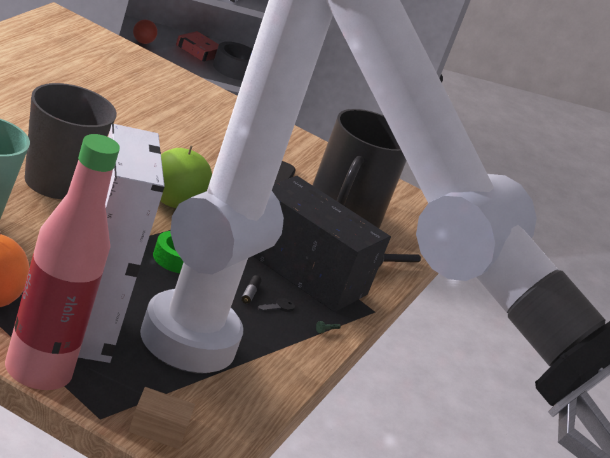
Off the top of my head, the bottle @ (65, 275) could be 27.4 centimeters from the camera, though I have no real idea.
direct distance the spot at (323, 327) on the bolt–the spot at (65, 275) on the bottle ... 34.8 centimeters.
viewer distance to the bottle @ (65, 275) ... 119.2 centimeters.
